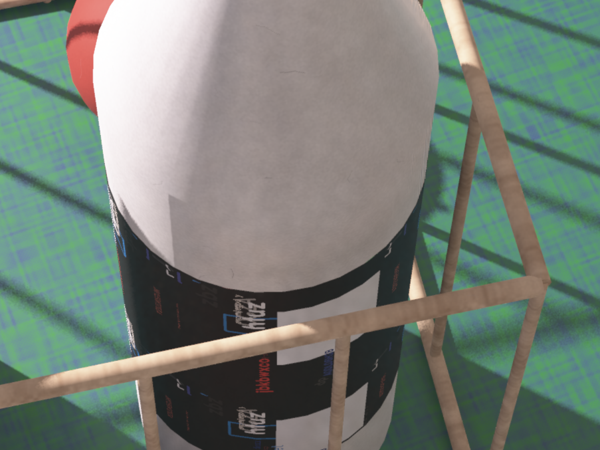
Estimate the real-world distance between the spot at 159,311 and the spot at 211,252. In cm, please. 5.1 cm.
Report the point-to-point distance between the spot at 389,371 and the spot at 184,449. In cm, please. 6.3 cm.
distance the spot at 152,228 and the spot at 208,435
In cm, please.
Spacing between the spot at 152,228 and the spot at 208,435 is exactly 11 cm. 11 cm.
